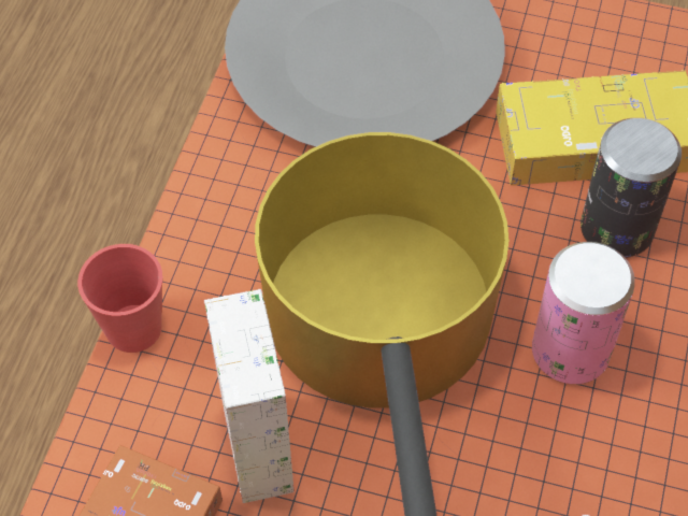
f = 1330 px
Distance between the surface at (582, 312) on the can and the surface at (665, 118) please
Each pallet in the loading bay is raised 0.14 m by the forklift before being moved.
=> The Euclidean distance from the surface at (582, 312) on the can to the surface at (665, 118) measures 0.282 m.
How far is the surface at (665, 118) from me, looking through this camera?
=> The surface at (665, 118) sits 1.2 m from the camera.
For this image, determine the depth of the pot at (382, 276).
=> Relative to the camera, the pot at (382, 276) sits at a depth of 1.155 m.
